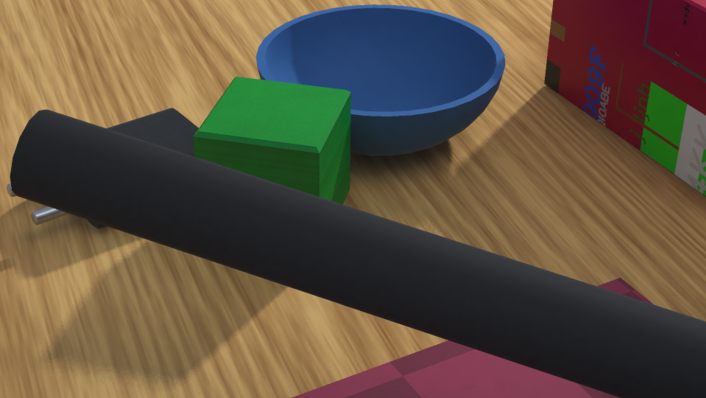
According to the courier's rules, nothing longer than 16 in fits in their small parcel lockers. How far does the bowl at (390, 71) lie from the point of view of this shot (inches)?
Maybe 17.9 in.
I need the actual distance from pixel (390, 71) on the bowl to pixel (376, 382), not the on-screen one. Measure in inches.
Around 6.5 in, point to point.
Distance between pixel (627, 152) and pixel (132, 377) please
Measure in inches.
Roughly 7.6 in in a straight line.
